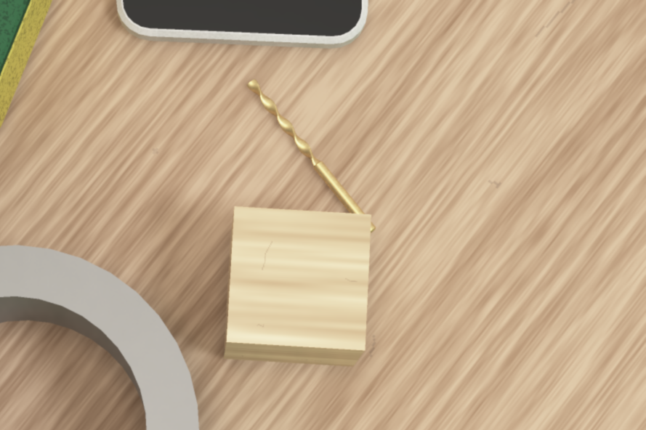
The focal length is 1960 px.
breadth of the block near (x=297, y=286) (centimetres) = 3.9
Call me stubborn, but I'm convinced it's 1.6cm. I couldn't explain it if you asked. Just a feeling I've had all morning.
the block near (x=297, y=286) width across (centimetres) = 3.9
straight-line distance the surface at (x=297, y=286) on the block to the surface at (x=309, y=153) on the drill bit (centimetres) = 6
